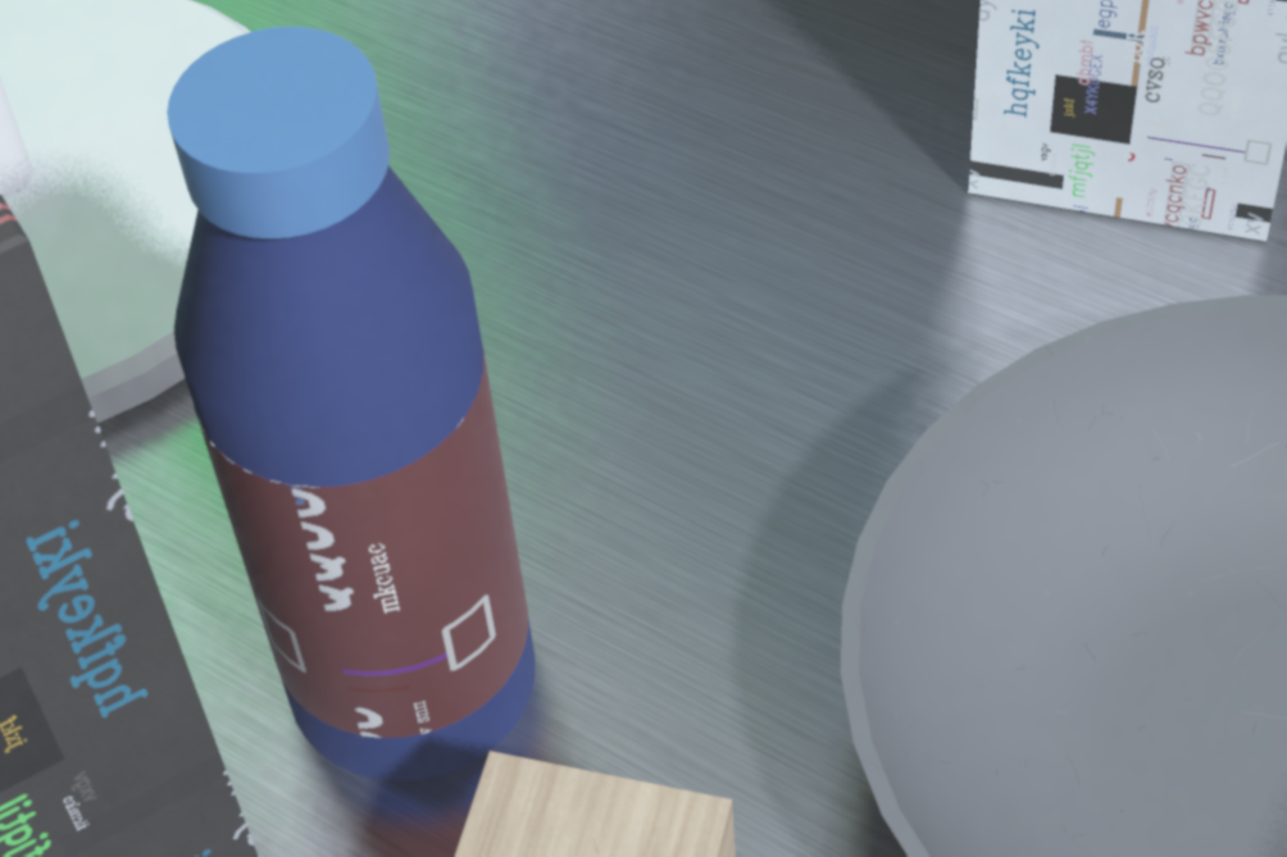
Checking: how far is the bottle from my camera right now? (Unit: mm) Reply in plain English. 353 millimeters.
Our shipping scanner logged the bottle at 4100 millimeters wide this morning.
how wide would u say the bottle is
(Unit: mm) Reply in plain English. I think there's been a mix-up: it looks like 45 millimeters, not 4100 millimeters.
